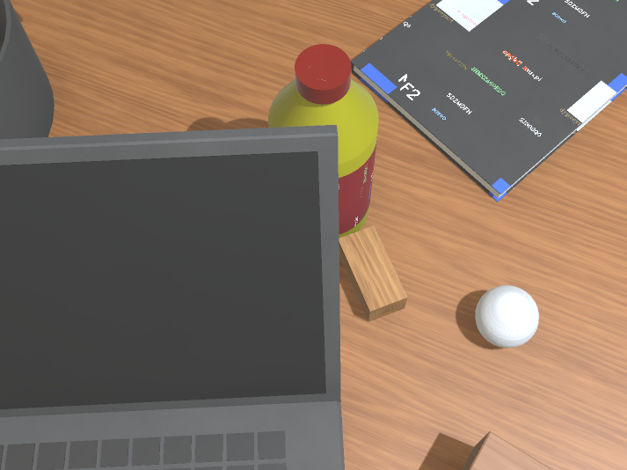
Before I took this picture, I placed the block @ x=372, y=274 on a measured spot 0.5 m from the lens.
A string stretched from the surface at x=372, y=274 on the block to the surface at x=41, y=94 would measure 0.274 m.
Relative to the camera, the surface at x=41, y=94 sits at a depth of 0.556 m.
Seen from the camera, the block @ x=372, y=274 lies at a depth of 0.5 m.
